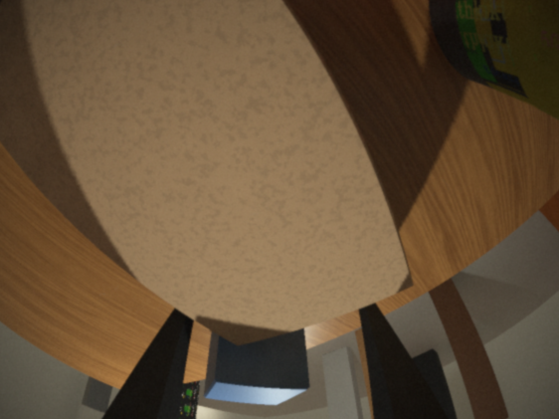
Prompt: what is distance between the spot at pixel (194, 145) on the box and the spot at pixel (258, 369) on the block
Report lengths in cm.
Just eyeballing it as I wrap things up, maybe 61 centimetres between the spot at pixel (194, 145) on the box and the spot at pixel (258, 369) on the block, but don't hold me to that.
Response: ~11.1 centimetres

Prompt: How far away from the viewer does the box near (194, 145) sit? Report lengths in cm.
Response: ~5.2 centimetres

